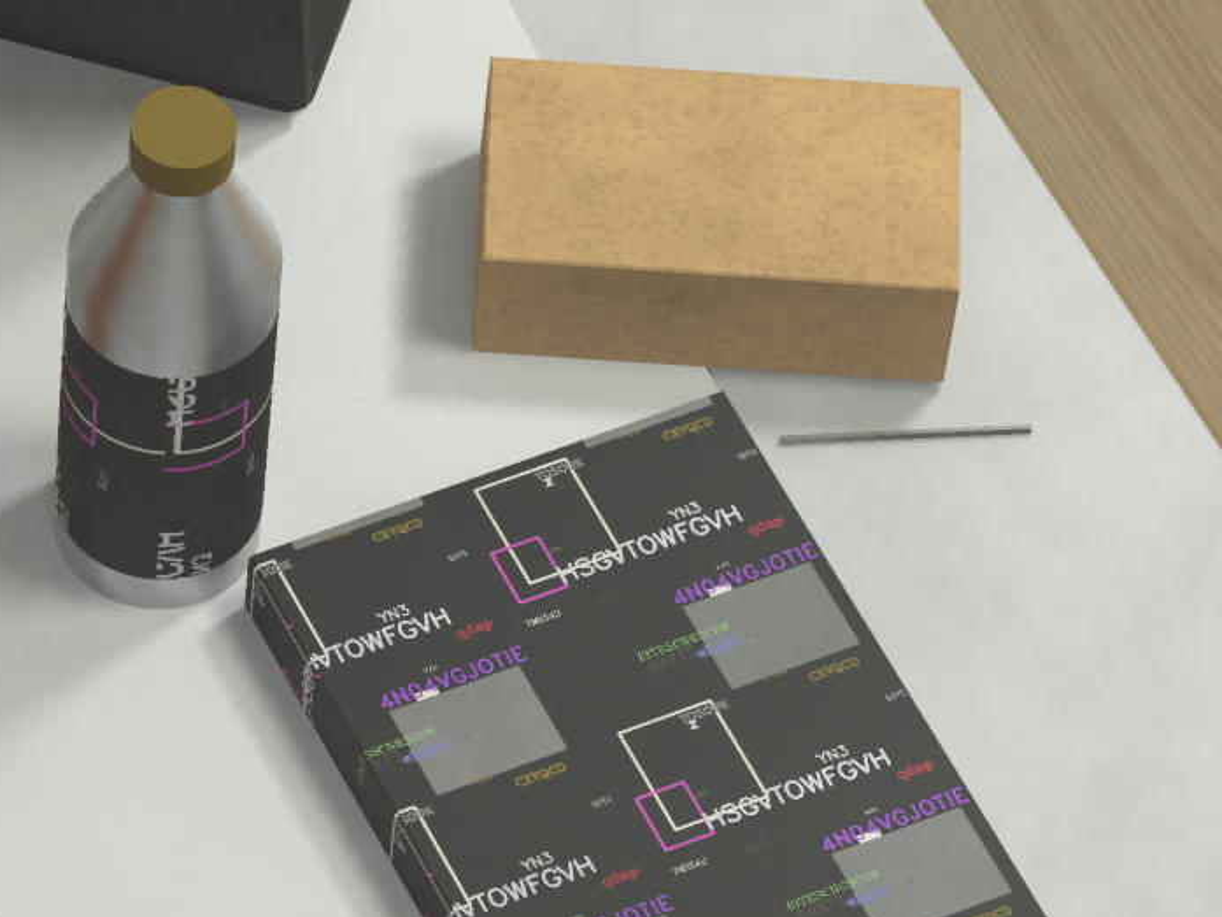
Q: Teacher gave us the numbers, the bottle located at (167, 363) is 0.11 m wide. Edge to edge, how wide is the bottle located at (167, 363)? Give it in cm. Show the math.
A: True size ≈ 11.0 cm (from the question)
No estimate is needed, so the answer is 11.0 cm.
